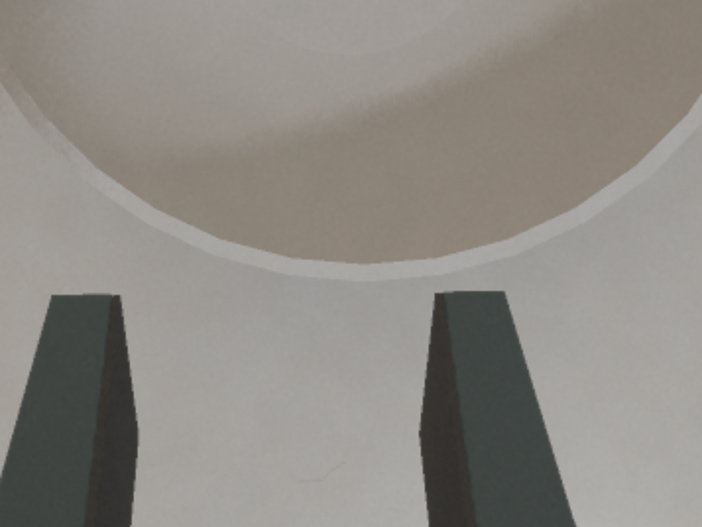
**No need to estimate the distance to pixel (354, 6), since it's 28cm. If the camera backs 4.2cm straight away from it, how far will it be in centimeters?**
32.2cm.

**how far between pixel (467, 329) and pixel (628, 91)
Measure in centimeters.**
Approximately 15.2cm.

